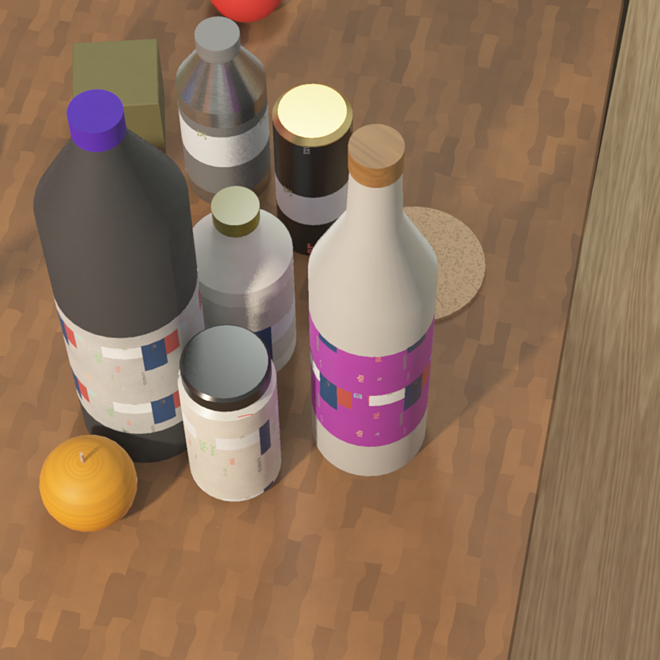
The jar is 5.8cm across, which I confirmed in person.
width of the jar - 5.8cm.
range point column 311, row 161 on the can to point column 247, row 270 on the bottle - 9.8cm.
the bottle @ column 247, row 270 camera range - 112.1cm.
